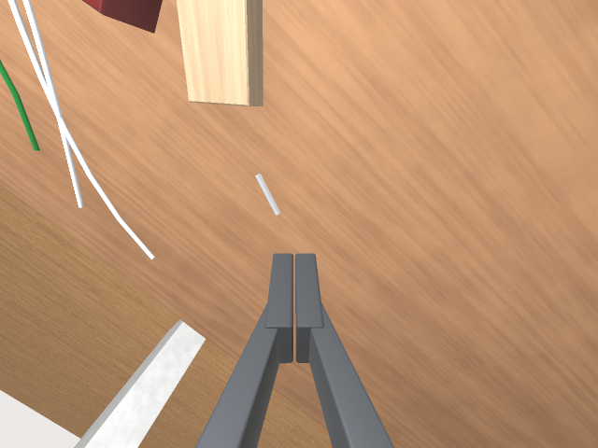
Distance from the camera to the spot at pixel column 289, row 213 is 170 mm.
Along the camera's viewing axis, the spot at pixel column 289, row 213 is 170 mm out.
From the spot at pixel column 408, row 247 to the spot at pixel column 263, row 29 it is 151 mm.
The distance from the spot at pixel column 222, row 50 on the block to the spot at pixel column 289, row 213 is 96 mm.
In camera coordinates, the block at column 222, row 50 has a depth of 115 mm.
